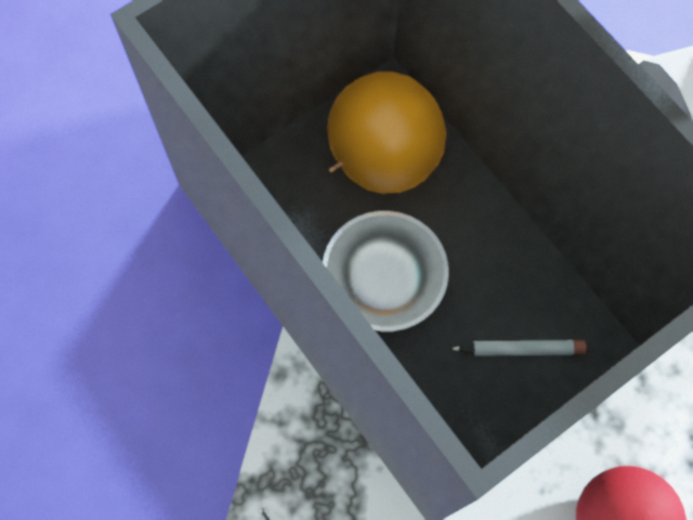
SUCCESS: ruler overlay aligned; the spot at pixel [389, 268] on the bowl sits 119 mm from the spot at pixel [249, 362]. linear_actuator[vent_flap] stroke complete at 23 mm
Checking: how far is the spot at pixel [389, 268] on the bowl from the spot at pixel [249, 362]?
In the real scene, the spot at pixel [389, 268] on the bowl and the spot at pixel [249, 362] are separated by 119 mm, point to point.

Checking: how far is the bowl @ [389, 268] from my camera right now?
The camera is separated from the bowl @ [389, 268] by 671 mm.

